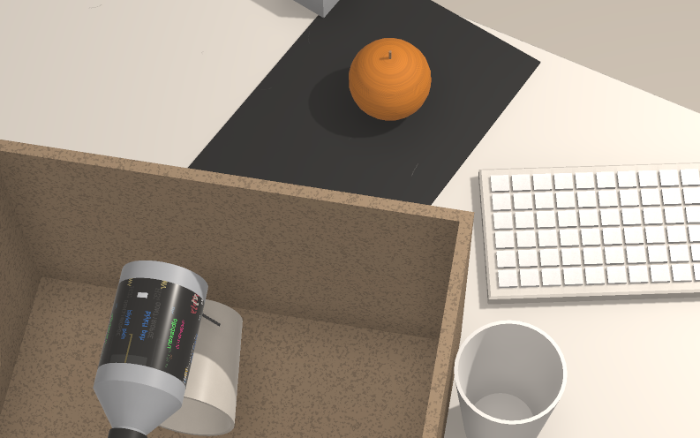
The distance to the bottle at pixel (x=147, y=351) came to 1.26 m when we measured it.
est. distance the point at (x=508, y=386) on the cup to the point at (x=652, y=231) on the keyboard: 0.19 m
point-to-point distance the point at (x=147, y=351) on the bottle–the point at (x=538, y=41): 1.27 m
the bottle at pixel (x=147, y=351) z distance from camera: 1.26 m
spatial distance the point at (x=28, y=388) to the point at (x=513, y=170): 0.45 m
